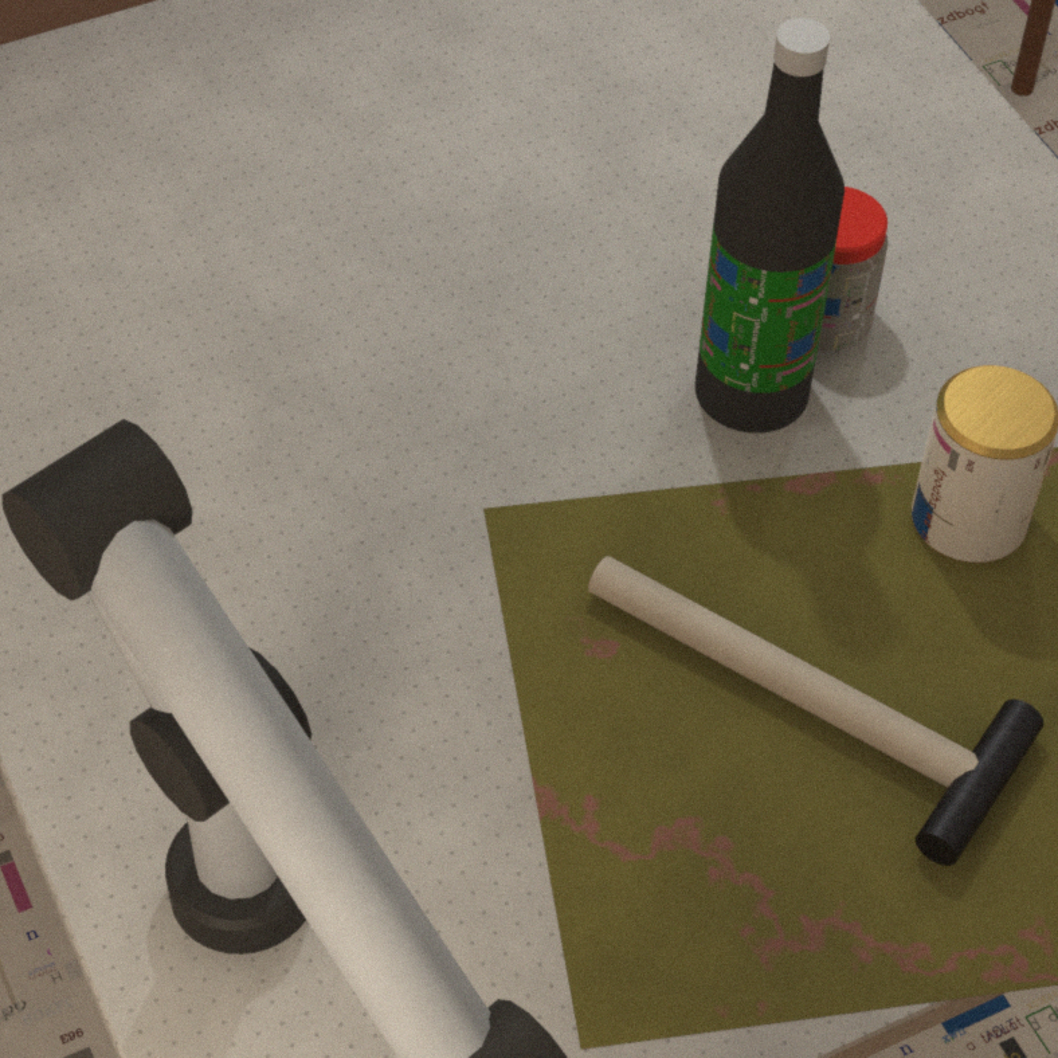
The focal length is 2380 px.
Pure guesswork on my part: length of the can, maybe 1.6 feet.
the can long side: 0.4 feet
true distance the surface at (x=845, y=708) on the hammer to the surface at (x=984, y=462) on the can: 0.6 feet
